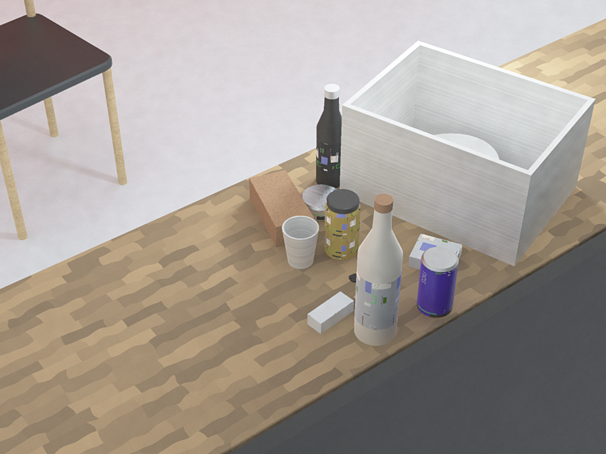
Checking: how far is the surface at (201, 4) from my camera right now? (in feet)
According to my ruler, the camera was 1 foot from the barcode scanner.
13.8 feet.
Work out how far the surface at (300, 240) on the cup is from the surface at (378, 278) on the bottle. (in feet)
Around 0.8 feet.
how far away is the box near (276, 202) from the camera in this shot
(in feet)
6.6 feet, roughly.
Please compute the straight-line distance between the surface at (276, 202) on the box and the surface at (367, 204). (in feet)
Around 0.7 feet, point to point.
